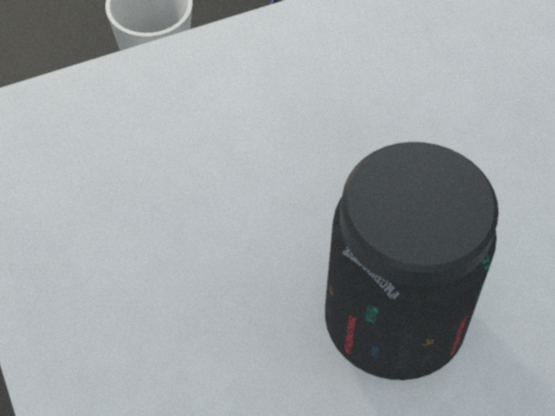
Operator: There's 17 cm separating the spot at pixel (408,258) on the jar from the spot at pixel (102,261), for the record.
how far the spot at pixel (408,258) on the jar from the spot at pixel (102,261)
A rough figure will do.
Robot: 17 cm.
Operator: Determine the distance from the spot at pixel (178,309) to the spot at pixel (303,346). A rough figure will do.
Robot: 6 cm.
